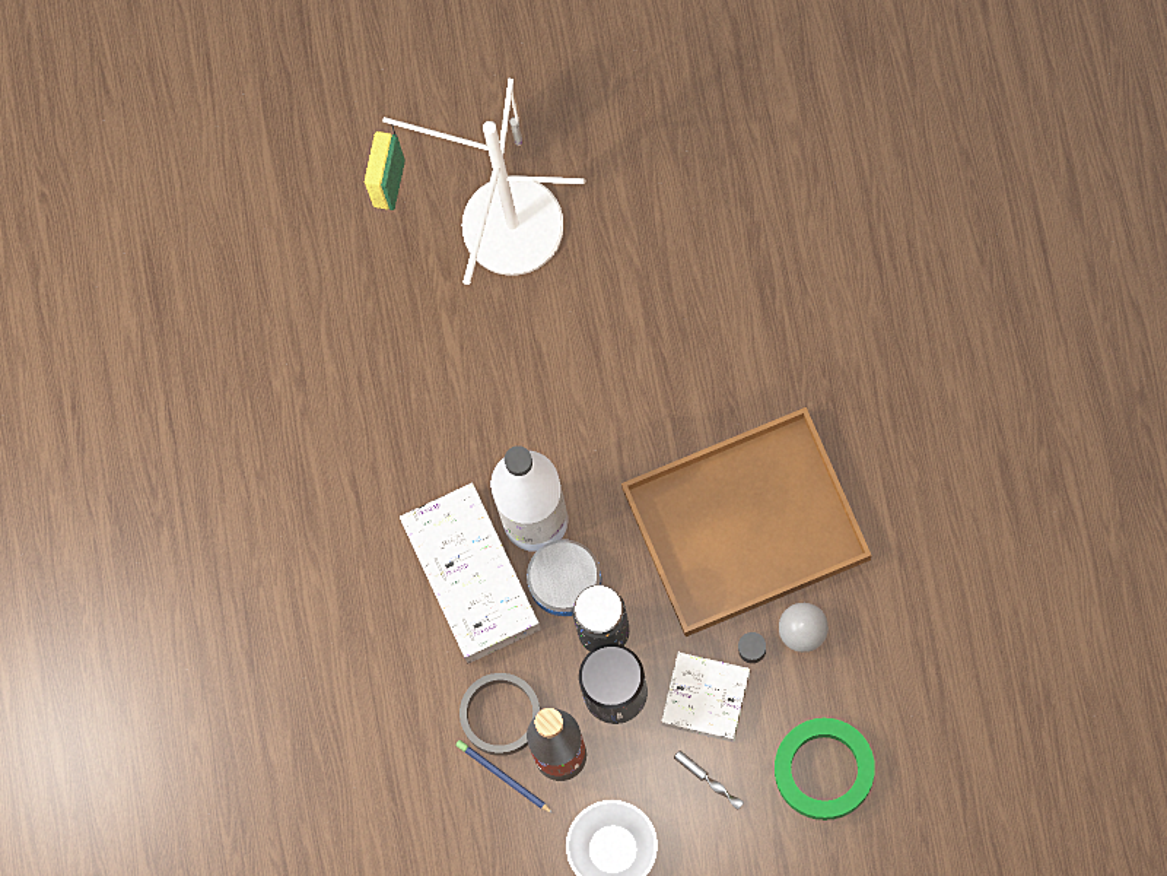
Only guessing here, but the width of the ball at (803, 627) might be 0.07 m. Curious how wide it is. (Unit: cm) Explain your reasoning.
Depth ≈ 434.4 cm
Endpoints: (779, 627), (827, 627)
Size in the image = 827 - 779 = 48 px
Focal length ≈ 3820 px
True size = depth · size in the image / focal length = 434.4 · 48 / 3820 = 5.5 cm
